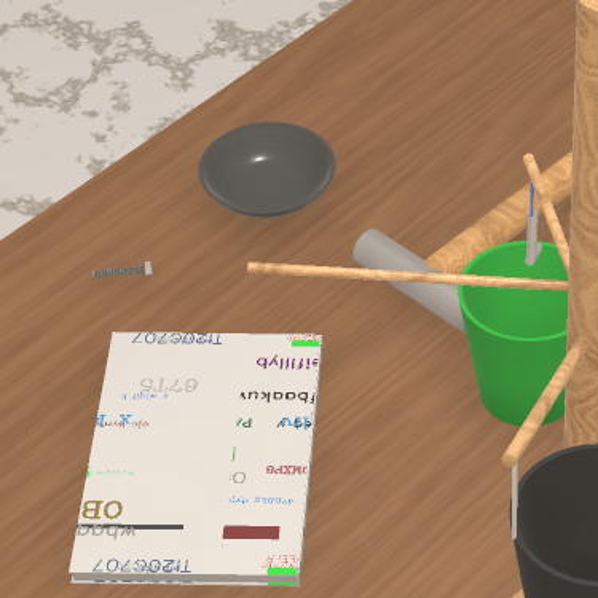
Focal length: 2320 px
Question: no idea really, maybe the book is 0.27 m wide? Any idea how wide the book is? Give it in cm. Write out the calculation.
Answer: Depth: about 147.9 cm
Edges: (92, 449), (309, 470)
Apparent size = sqrt((309 - 92)^2 + (470 - 449)^2) = 218 px
True size = depth * apparent size / focal length = 147.9 * 218 / 2320 = 13.9 cm
